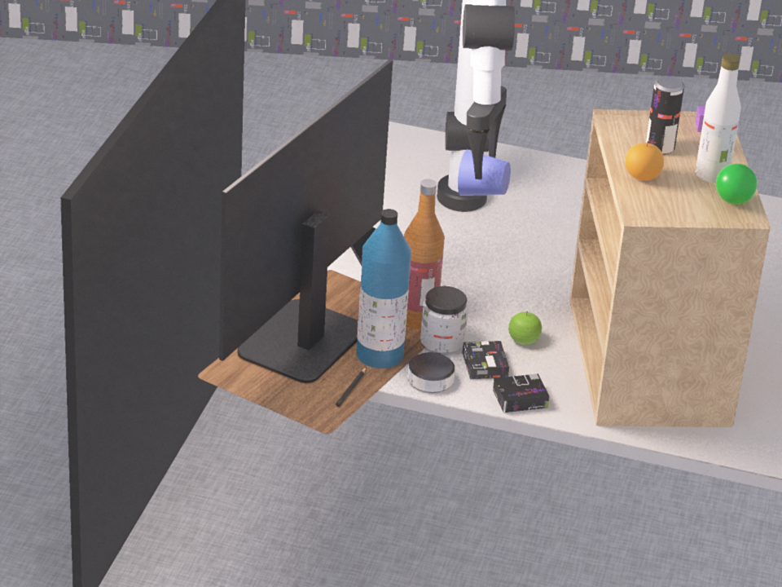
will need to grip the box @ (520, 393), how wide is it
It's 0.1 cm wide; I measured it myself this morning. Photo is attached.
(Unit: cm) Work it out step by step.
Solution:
0.1 cm can't be right, so I'll go by the picture.
Distance ≈ 398.0 cm
Edges: (495, 395), (546, 390)
Size in the image = √((546 - 495)² + (395 - 390)²) = 51 px
Focal length ≈ 2200 px
Actual size = distance × size in the image / focal length = 398.0 × 51 / 2200 = 9.2 cm
